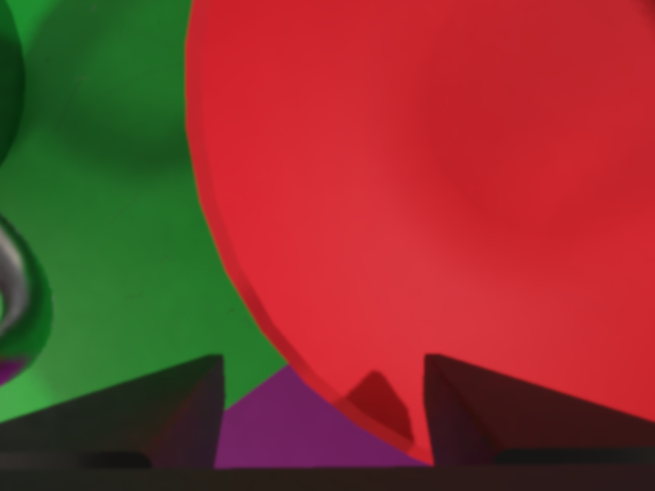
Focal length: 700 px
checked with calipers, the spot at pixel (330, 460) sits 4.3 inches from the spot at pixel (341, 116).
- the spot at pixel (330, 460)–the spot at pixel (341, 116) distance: 4.3 inches
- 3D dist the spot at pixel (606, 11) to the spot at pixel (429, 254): 3 inches
